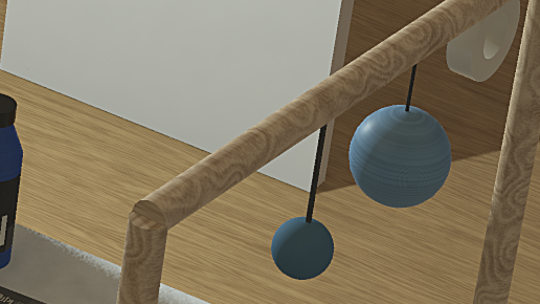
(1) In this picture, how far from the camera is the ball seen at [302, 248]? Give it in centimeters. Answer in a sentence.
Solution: The depth of the ball seen at [302, 248] is 262 cm.
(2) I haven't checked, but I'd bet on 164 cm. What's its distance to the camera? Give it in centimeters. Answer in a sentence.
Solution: The depth of the ball seen at [302, 248] is 262 cm.
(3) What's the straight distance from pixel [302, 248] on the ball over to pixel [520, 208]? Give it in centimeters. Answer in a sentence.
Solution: From pixel [302, 248] on the ball to pixel [520, 208] it is 32 cm.
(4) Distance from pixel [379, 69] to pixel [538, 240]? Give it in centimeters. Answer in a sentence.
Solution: The straight-line distance between pixel [538, 240] and pixel [379, 69] is 210 cm.
